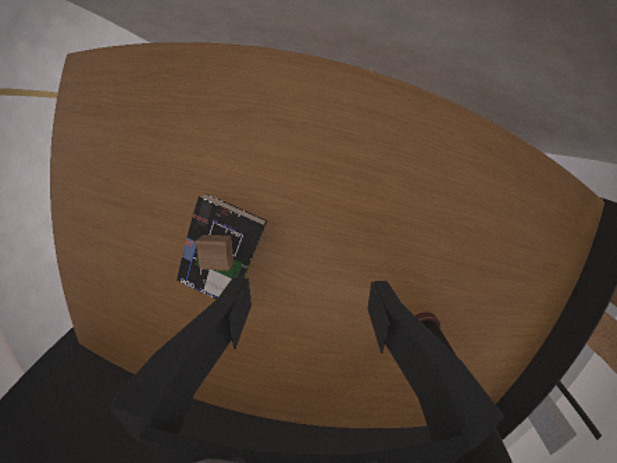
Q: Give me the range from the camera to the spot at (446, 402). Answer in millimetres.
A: 64 mm or so.
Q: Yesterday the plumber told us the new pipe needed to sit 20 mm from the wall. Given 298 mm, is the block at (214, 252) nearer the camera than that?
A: No.
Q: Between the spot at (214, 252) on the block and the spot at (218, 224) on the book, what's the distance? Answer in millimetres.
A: About 49 mm, straight-line.
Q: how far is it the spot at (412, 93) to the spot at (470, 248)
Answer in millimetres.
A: Around 323 mm.
